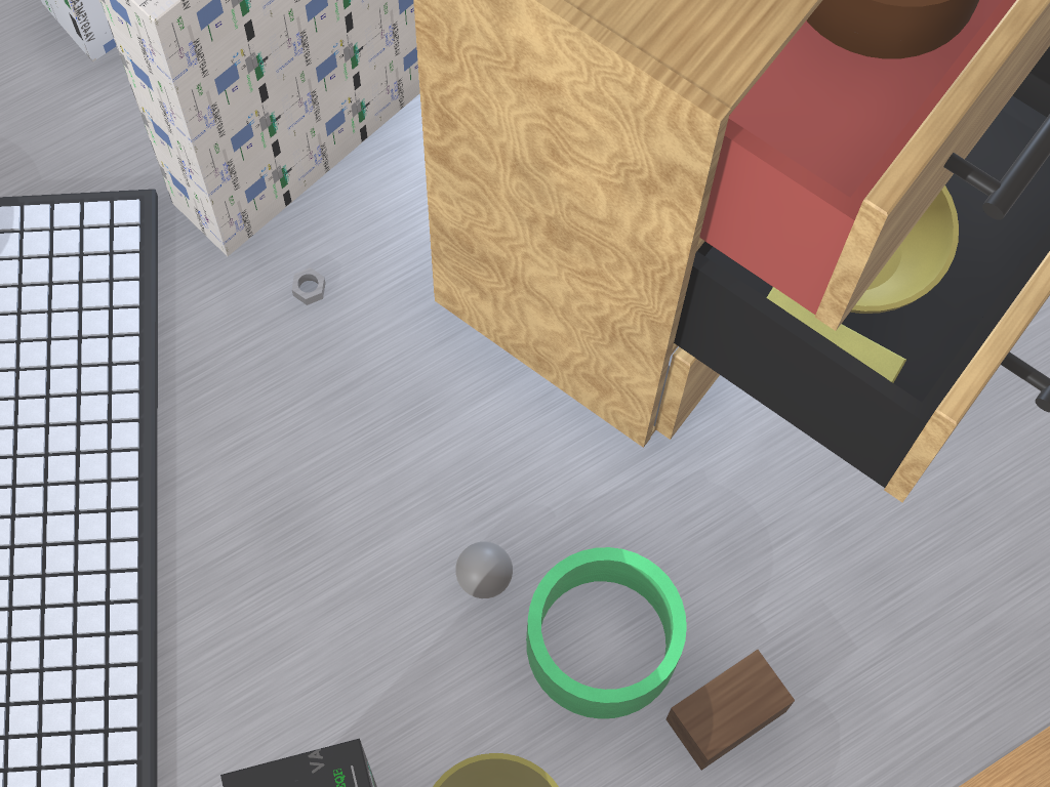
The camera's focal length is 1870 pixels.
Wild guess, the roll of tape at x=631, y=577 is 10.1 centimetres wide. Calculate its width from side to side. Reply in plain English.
Maybe 9 centimetres.
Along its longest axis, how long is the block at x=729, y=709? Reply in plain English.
around 6.6 centimetres
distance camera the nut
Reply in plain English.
Depth: 119.2 centimetres.
